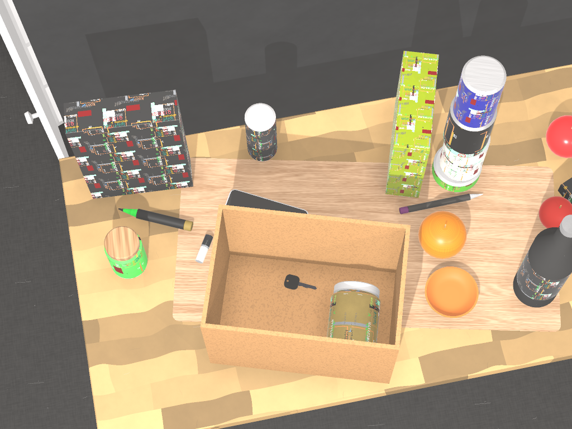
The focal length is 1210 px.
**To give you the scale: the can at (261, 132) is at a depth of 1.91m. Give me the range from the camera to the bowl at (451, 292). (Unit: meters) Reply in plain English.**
1.93m from the camera.

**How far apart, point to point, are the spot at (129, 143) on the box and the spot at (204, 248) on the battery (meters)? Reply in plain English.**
0.23m

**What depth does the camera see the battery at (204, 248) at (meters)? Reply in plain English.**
It's 1.95m away.

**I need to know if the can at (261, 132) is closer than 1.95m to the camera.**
Yes

